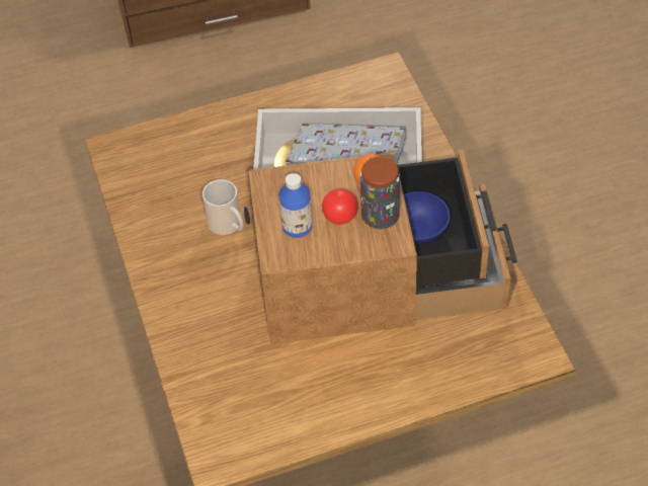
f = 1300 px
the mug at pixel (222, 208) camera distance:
2.84 m
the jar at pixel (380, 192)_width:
0.07 m
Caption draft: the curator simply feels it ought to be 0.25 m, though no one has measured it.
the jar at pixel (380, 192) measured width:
0.07 m
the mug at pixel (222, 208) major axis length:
0.12 m
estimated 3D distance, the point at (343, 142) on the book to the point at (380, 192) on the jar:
0.49 m
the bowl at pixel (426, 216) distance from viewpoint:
2.75 m
